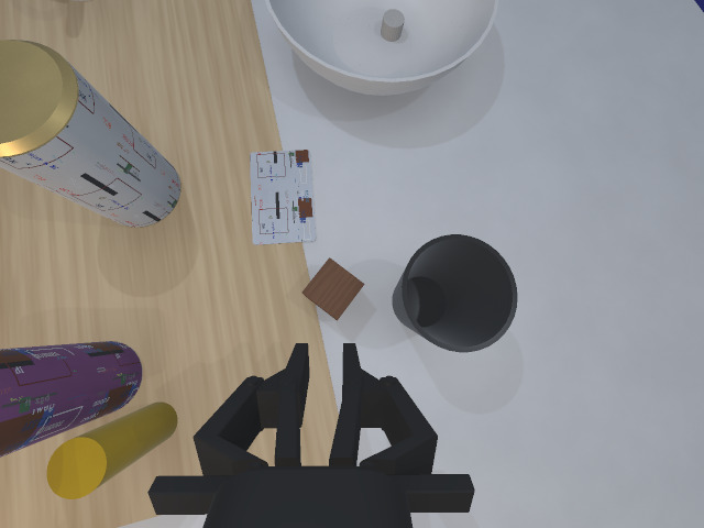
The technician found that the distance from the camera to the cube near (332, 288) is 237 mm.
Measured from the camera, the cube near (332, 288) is 237 mm away.
